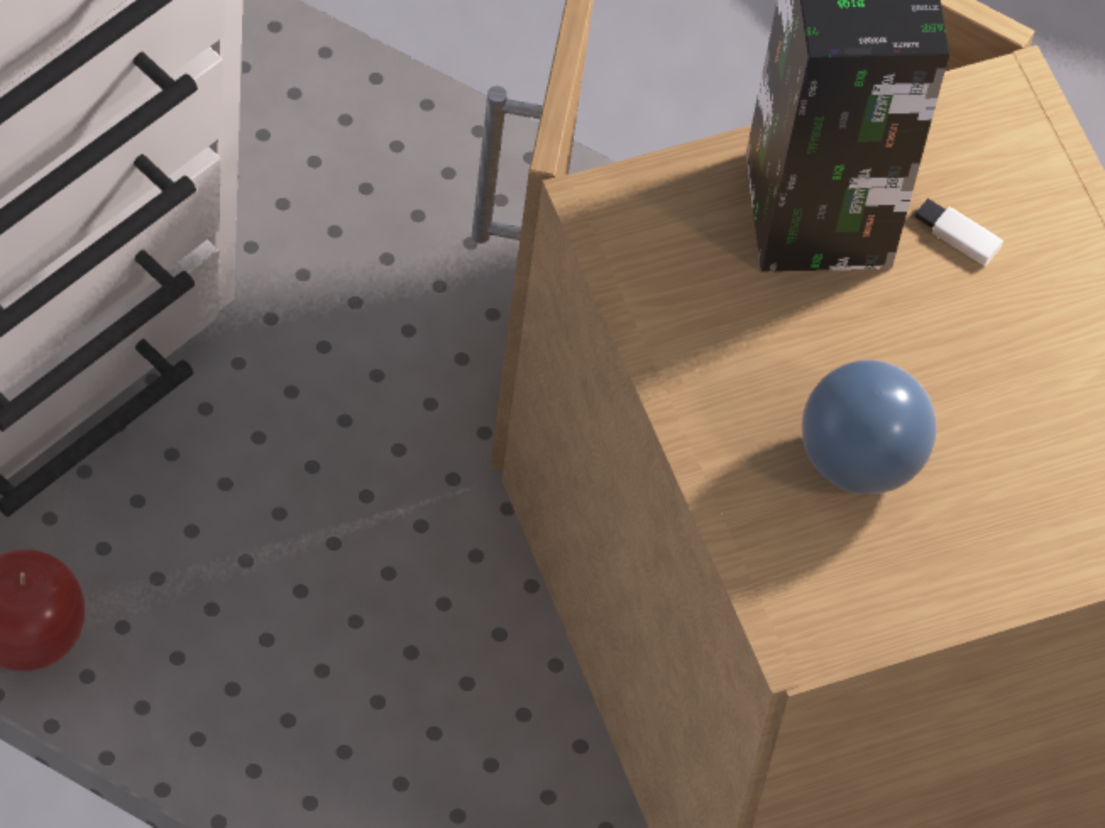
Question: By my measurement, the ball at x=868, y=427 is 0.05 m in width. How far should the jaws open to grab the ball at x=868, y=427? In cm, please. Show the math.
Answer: Actual span = 5.0 cm (your figure)
So the width is 5.0 cm.
